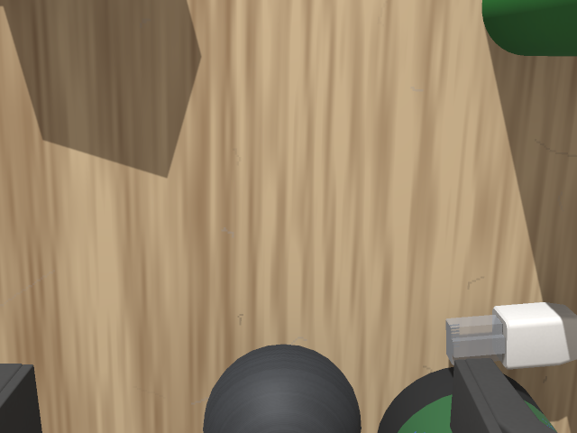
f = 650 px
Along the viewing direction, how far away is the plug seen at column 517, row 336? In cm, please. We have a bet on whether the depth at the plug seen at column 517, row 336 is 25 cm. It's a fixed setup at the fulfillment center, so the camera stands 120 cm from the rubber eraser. 18
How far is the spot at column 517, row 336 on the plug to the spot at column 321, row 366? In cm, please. 6
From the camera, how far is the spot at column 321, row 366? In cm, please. 17
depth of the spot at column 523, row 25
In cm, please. 15
